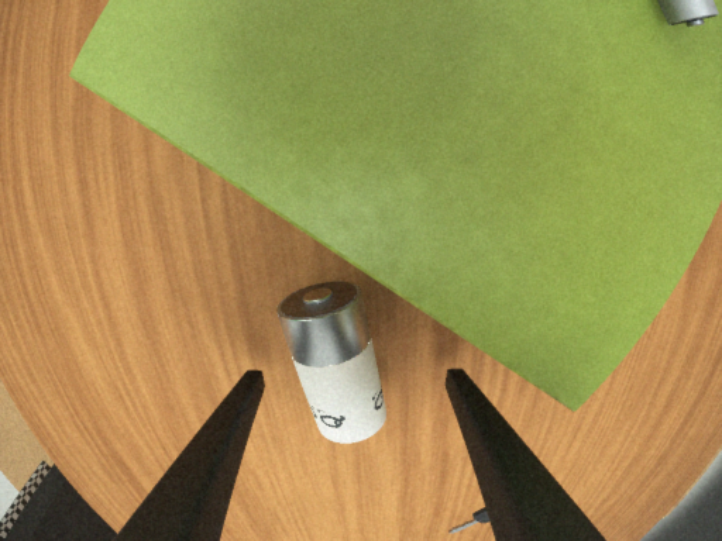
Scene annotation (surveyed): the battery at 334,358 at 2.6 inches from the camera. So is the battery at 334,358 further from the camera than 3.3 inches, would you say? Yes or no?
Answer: no
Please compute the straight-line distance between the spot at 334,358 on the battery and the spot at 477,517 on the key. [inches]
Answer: 5.2
